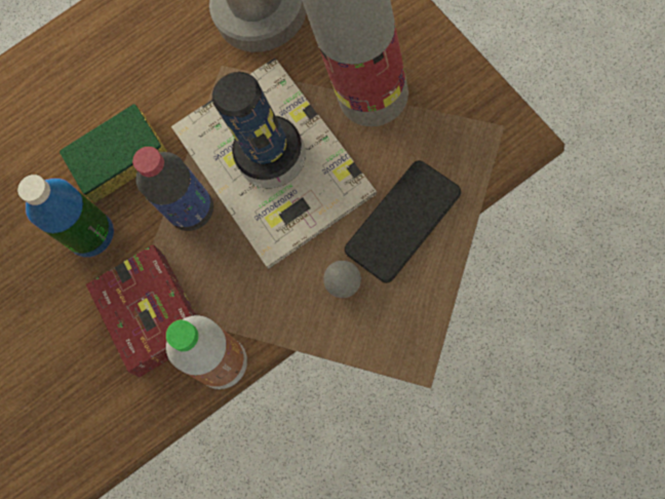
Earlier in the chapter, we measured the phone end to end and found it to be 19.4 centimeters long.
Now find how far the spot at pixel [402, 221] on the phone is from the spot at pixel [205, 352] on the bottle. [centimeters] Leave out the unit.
37.7
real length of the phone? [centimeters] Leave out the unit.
19.4
